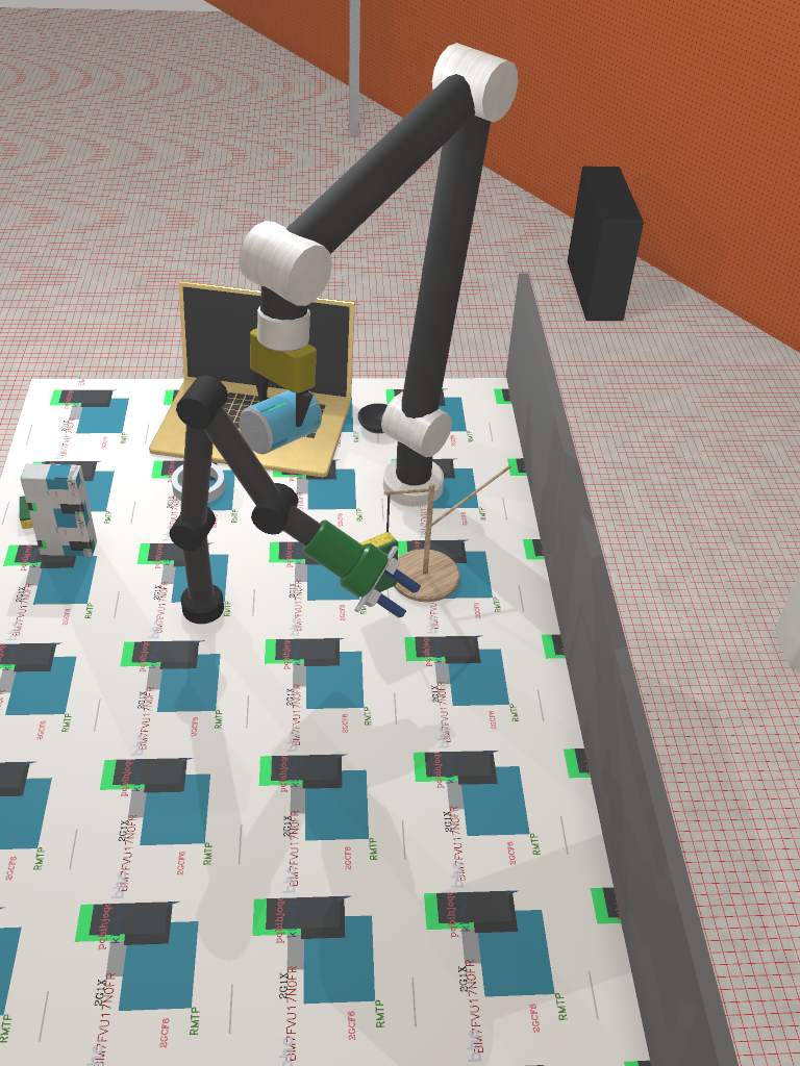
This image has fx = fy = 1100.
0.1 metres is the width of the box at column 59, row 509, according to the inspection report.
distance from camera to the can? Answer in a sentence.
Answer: The z-distance from the camera to the can is 1.6 metres.
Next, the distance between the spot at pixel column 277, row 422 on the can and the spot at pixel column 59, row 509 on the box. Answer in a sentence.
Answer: The straight-line distance between the spot at pixel column 277, row 422 on the can and the spot at pixel column 59, row 509 on the box is 0.47 metres.
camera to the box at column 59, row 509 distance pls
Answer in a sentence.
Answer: The camera sees the box at column 59, row 509 at a depth of 1.84 metres.
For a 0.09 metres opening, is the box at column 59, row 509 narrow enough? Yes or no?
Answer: No
